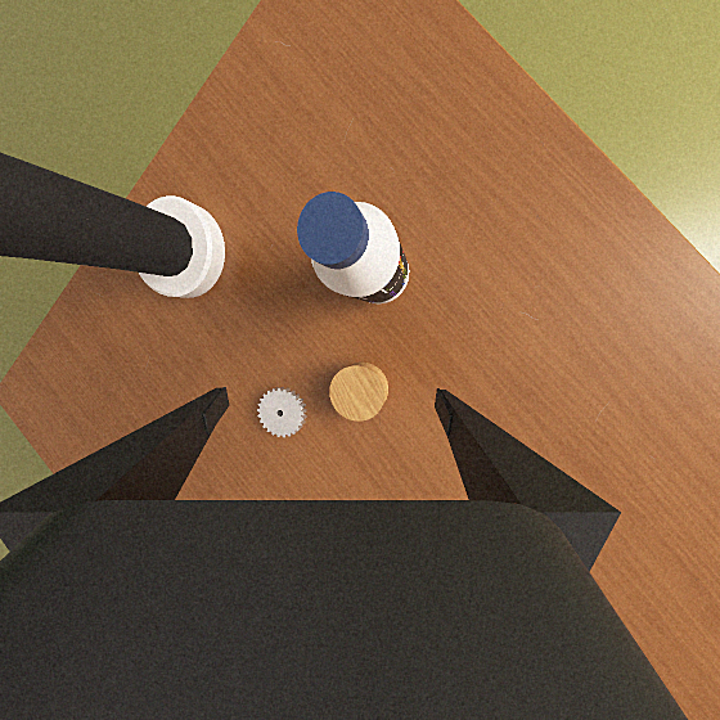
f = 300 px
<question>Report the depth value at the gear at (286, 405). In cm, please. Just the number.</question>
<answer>28.3</answer>
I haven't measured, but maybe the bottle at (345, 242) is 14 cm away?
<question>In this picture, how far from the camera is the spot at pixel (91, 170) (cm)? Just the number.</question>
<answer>102.4</answer>
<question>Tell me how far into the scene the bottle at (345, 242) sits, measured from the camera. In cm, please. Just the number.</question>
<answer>12.9</answer>
